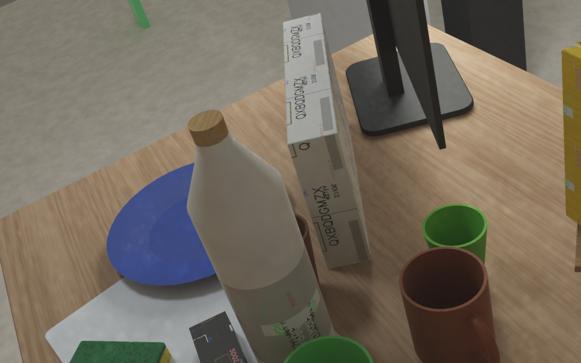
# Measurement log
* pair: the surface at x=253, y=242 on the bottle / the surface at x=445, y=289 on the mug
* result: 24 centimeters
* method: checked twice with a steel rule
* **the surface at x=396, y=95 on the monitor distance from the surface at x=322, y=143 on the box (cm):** 38
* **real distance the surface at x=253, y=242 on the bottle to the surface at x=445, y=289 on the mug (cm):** 24
